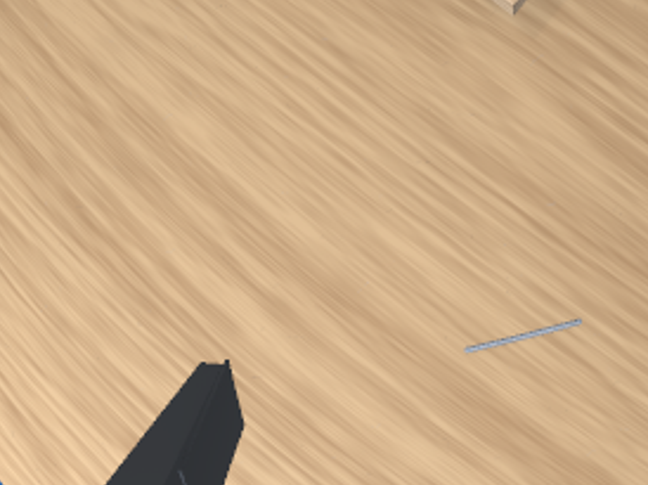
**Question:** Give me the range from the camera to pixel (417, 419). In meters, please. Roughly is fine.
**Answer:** 0.4 metres

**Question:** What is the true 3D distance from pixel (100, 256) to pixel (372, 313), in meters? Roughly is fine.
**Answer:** 0.2 metres

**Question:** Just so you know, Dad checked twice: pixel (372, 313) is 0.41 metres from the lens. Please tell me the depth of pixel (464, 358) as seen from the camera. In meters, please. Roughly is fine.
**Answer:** 0.4 metres

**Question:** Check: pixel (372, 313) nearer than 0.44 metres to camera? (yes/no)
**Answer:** Yes

